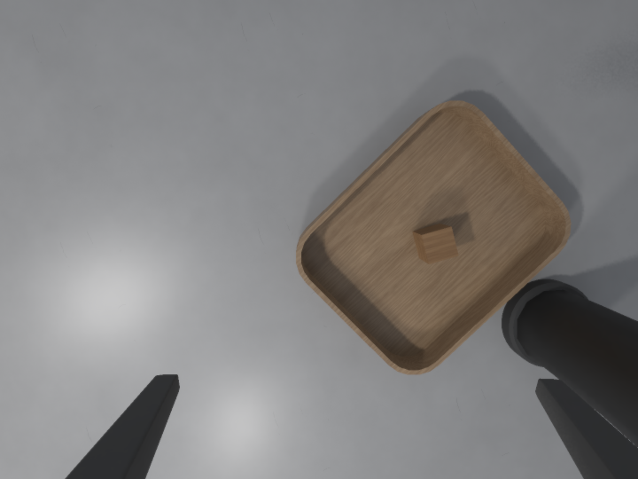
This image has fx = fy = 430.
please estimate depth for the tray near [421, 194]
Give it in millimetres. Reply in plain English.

Close to 436 mm.

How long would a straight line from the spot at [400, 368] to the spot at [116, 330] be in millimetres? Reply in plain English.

Approximately 291 mm.

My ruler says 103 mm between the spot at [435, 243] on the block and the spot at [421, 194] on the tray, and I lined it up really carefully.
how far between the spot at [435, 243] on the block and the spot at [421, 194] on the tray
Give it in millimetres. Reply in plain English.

103 mm, as you mentioned.

